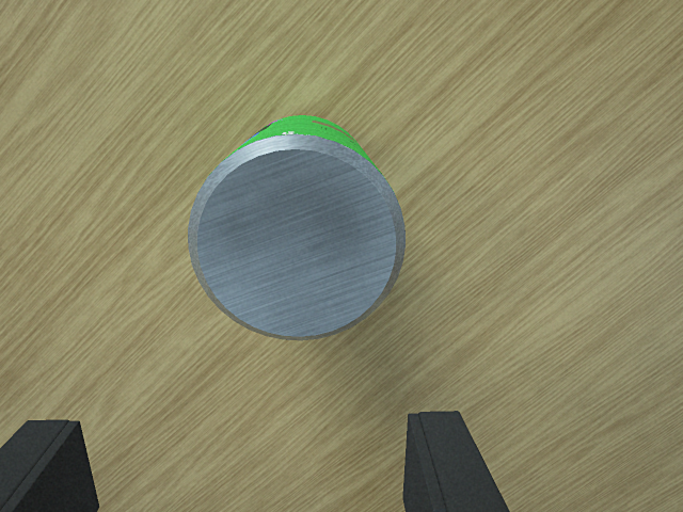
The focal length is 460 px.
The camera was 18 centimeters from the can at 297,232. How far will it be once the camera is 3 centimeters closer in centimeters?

15

